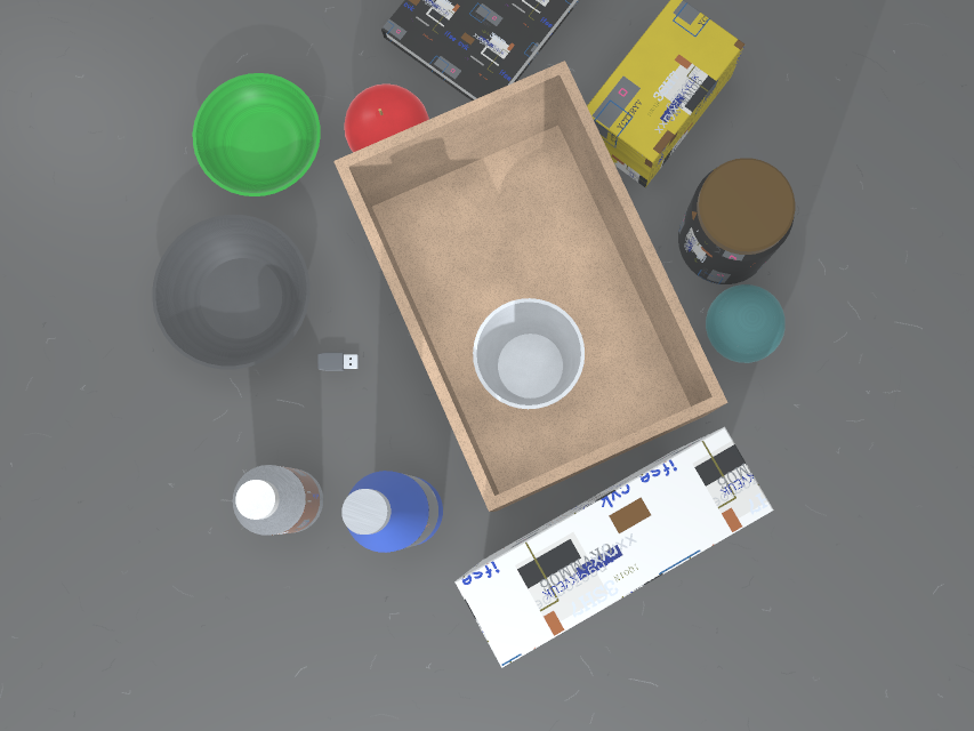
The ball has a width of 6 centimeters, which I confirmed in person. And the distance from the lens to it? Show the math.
Physical size ≈ 6.0 cm (from the question)
Opposite edges: (710, 341), (780, 305)
Apparent size = √((780 − 710)² + (341 − 305)²) = 79 px
Focal length ≈ 1120 px
Depth = focal length × physical size ÷ apparent size = 1120 × 6.0 ÷ 79 = 85.1 cm
